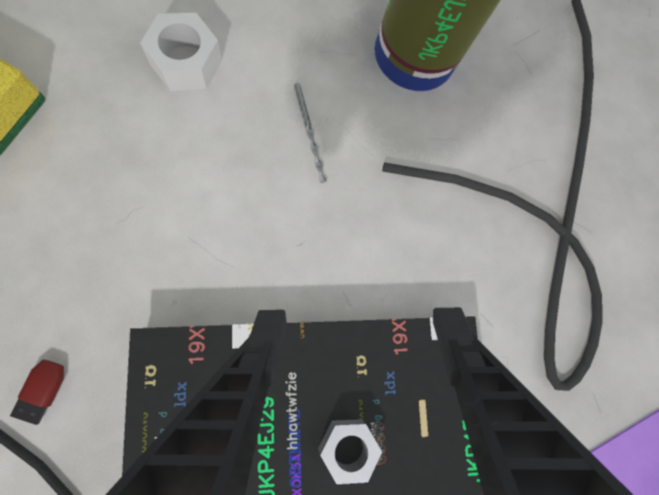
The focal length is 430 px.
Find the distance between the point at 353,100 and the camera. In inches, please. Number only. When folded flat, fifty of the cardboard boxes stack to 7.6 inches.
11.1
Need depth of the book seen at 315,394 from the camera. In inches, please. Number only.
8.7
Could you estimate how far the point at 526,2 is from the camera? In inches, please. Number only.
12.4
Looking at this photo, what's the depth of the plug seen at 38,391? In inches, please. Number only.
8.6
